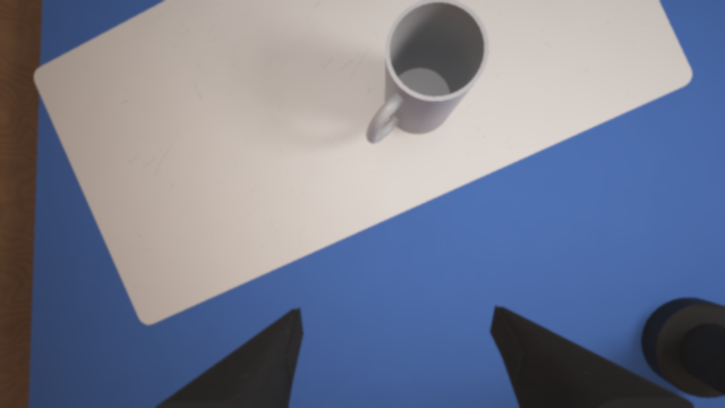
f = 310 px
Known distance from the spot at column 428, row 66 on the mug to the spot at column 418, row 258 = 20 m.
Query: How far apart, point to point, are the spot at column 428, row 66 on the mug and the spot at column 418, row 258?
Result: I think there's been a mix-up: it looks like 19.6 cm, not 20 m.
